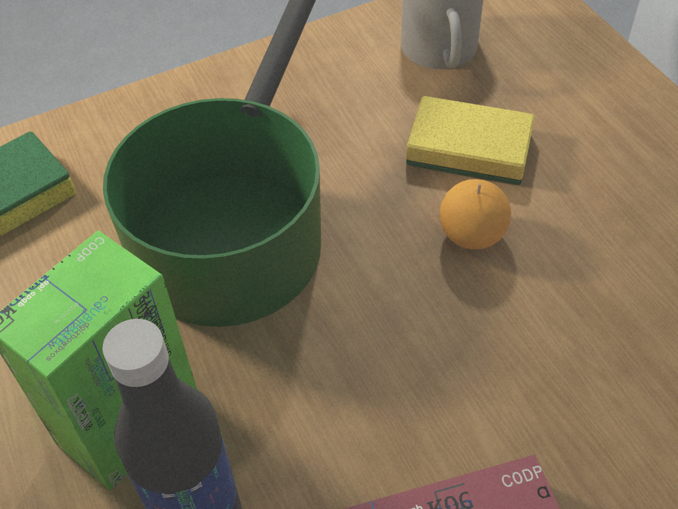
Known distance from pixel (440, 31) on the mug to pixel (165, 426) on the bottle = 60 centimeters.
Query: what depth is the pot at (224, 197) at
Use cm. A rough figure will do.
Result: ~91 centimeters
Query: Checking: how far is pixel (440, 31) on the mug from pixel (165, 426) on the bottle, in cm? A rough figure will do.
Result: 60 centimeters
